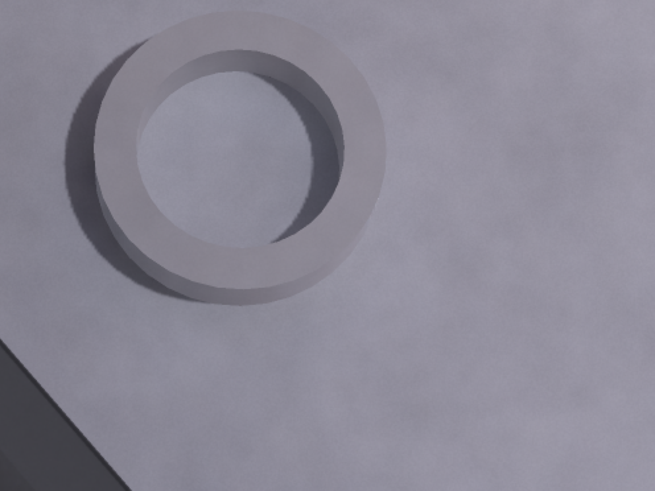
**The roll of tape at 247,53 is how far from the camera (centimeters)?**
Around 93.8 cm.

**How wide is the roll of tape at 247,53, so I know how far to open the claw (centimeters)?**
Around 10.6 cm.

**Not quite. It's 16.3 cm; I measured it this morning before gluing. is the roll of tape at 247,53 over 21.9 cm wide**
No.

